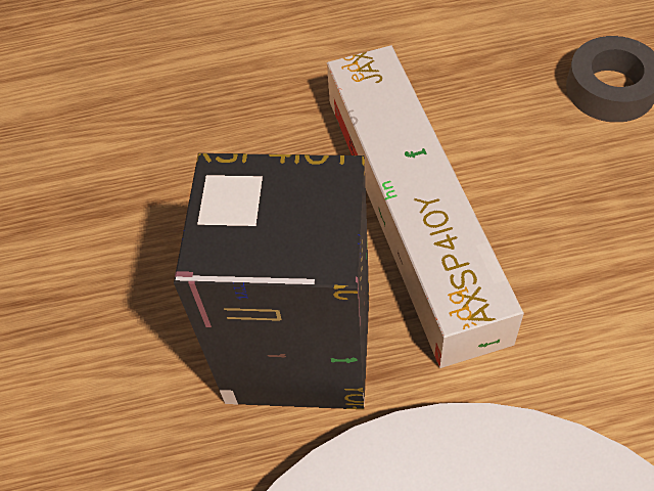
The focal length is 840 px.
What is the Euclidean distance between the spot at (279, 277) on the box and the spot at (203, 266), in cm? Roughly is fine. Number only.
3
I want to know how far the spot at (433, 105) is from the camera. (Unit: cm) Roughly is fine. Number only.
54
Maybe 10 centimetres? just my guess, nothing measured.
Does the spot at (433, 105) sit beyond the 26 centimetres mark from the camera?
yes
